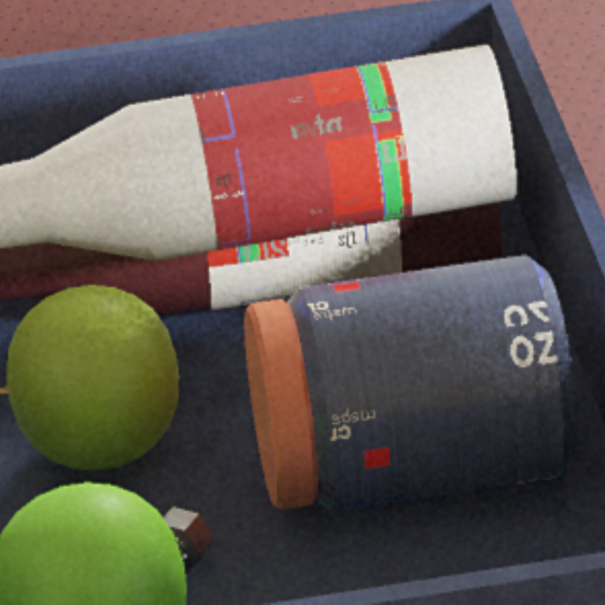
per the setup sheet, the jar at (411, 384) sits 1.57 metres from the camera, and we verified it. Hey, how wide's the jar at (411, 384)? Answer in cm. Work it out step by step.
Depth = 157.0 cm, as given
Endpoints: (395, 273), (427, 495)
Apparent size = sqrt((427 - 395)^2 + (495 - 273)^2) = 224 px
Focal length ≈ 4360 px
Physical size = depth * apparent size / focal length = 157.0 * 224 / 4360 = 8.1 cm
